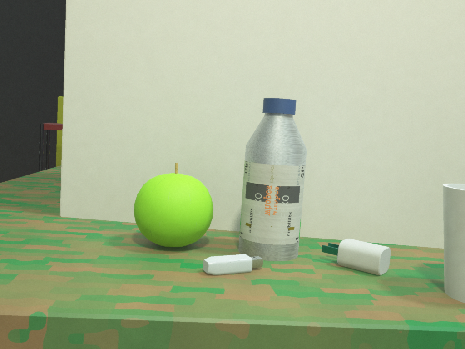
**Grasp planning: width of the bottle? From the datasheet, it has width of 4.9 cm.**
4.9 cm

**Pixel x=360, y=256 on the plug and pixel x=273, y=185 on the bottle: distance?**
It comes to 8.6 cm.

